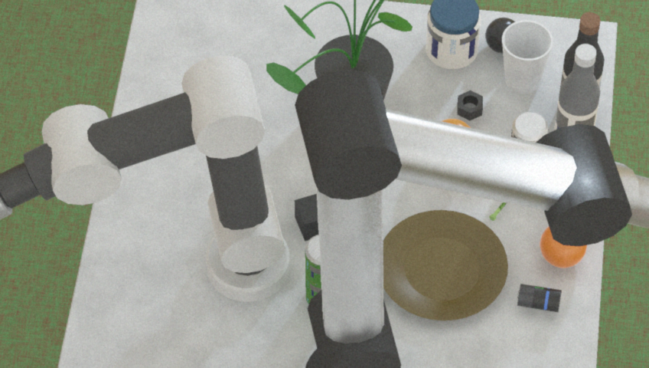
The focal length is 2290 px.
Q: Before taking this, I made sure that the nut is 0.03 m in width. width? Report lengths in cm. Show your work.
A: Physical span ≈ 3.0 cm (your figure)
So the width is 3.0 cm.
